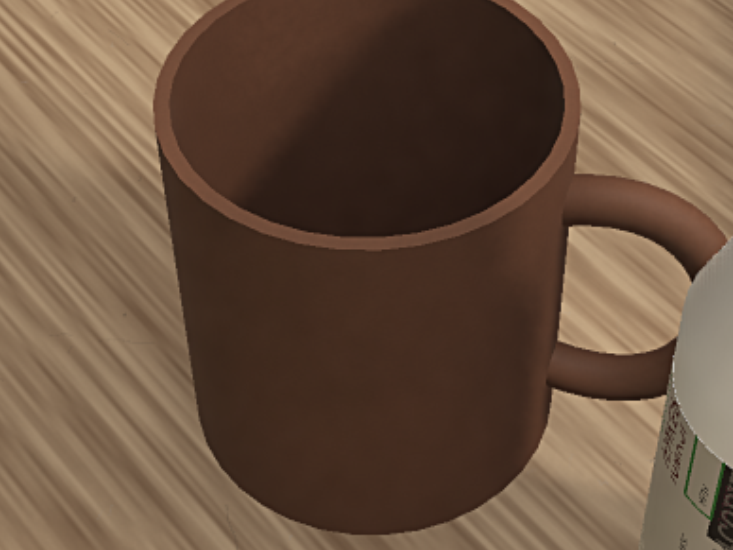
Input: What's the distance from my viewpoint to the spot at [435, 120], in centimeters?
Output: 36.8
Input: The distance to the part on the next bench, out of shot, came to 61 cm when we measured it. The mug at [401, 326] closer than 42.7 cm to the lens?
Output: Yes.
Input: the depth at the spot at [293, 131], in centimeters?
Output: 36.9
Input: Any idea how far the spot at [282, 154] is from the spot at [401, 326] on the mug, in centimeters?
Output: 7.9
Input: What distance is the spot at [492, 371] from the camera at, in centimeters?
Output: 32.7
